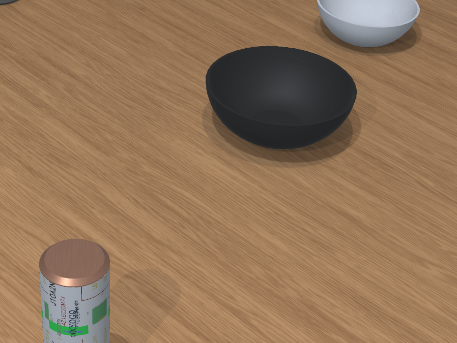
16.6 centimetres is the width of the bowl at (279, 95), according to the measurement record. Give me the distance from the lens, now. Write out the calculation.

True size = 16.6 cm (given)
Edges: (208, 97), (356, 97)
Size in pixels = 356 - 208 = 148 px
Focal length: about 970 px
Depth = focal length * true size / size in pixels = 970 * 16.6 / 148 = 108.8 cm
